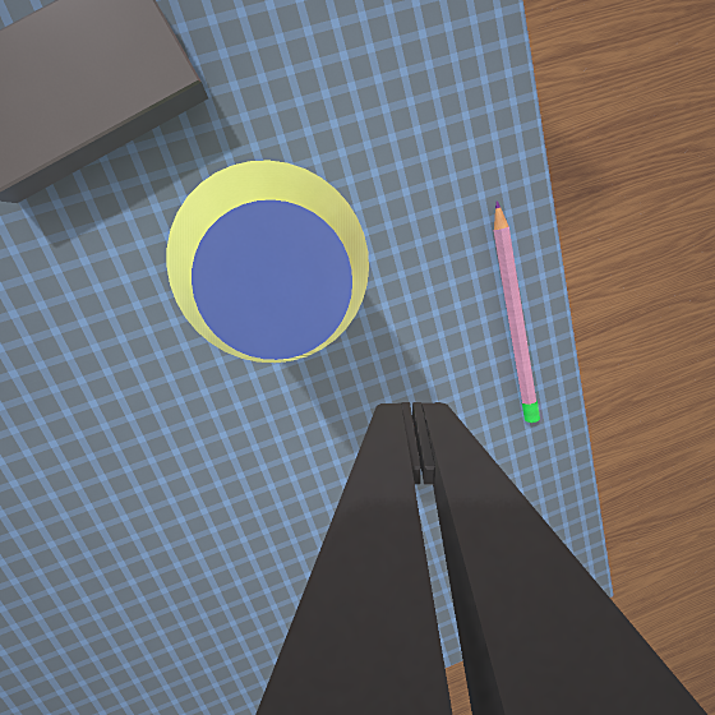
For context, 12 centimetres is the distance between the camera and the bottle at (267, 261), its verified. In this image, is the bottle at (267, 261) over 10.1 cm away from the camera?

Yes

